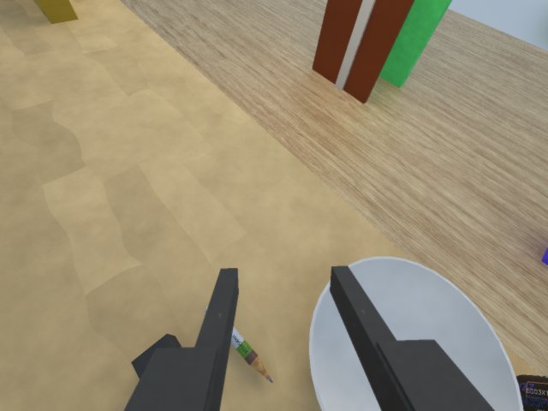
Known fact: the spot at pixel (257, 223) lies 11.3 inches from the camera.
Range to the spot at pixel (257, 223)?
It's 11.3 inches away.
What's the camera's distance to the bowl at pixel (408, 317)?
Depth: 9.5 inches.
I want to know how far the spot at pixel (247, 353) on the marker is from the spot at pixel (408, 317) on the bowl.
It comes to 6.4 inches.
